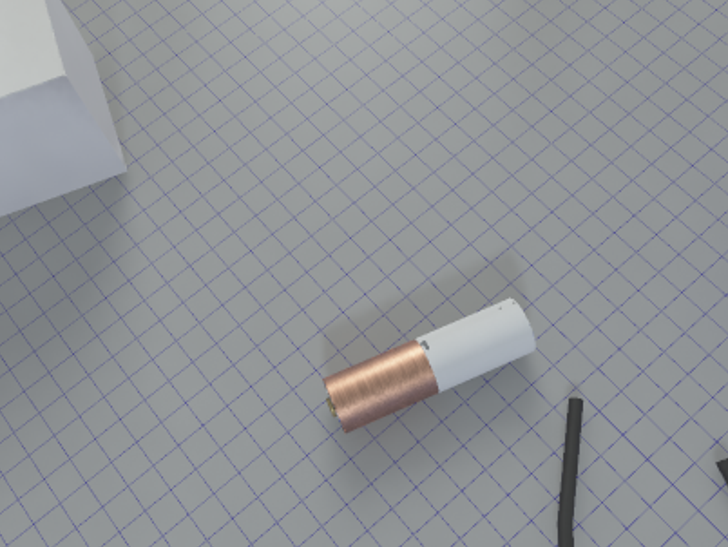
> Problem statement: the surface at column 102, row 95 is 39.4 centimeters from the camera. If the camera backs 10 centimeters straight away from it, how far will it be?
49.4 centimeters
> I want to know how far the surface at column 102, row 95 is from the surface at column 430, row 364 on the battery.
21.7 centimeters
